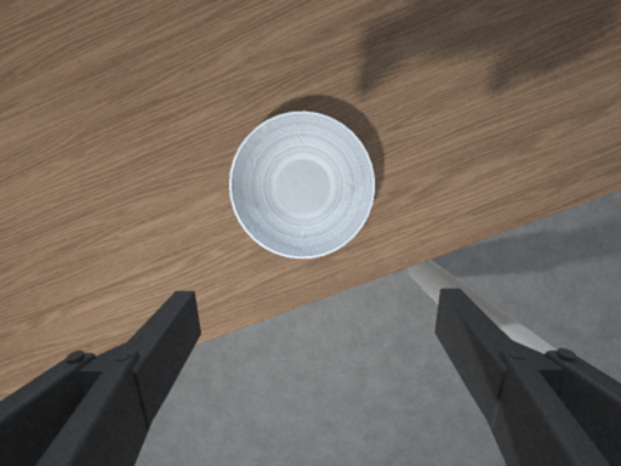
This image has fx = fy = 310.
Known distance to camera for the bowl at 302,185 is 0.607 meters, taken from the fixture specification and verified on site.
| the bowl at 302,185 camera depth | 0.607 meters |
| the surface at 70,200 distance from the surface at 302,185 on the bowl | 0.464 meters |
